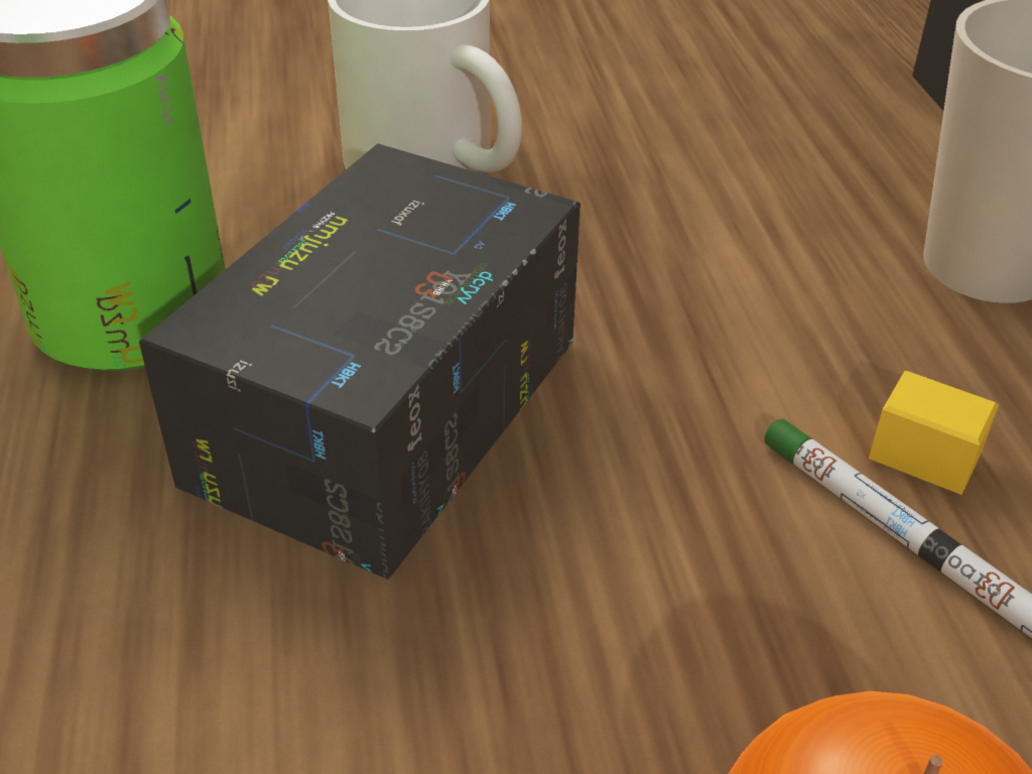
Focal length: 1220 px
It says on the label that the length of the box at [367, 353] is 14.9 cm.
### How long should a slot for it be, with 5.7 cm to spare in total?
20.6 cm

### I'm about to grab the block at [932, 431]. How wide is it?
About 3.4 cm

